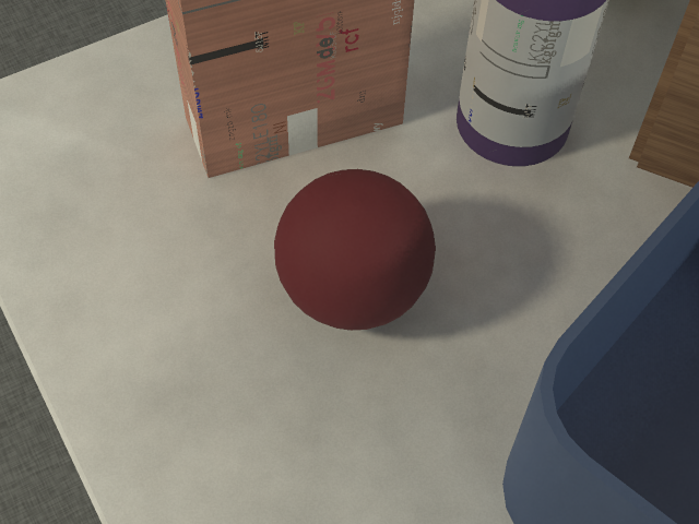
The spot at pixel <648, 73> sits 55 centimeters from the camera.
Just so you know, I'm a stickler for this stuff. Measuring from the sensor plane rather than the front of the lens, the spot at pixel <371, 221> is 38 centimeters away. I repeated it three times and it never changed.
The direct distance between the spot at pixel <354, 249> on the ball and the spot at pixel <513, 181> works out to 12 centimeters.
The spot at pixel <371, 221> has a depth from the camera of 38 centimeters.
